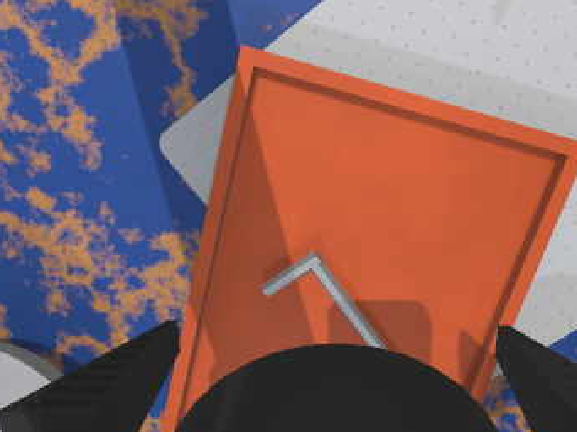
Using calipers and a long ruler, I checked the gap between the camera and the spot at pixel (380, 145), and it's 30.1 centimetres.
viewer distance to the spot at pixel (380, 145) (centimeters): 30.1
